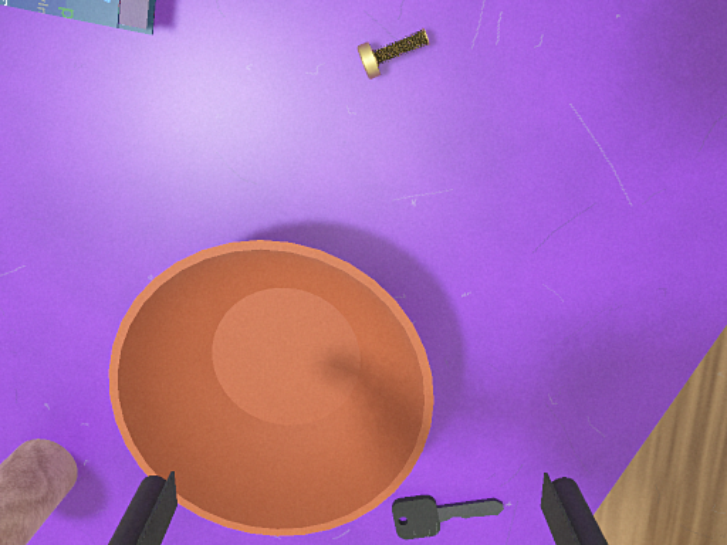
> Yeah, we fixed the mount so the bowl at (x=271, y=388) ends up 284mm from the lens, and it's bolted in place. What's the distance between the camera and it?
284mm
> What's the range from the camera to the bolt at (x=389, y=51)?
about 237mm
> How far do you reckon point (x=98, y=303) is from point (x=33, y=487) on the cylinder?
about 84mm
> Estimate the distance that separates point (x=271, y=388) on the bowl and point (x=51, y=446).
about 112mm
